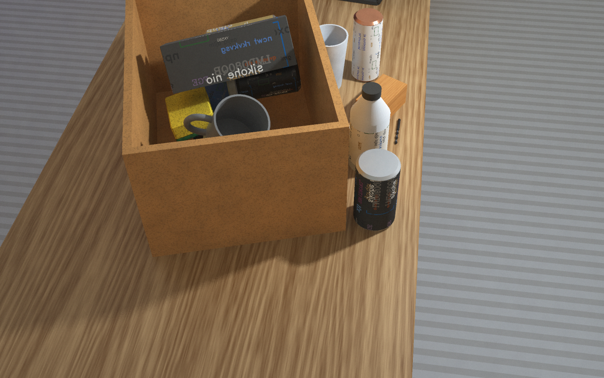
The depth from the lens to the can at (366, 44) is 127.2 centimeters.
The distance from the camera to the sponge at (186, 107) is 113.3 centimeters.
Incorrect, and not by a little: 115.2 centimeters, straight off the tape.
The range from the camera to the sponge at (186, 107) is 115.2 centimeters.
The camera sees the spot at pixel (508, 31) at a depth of 279.2 centimeters.
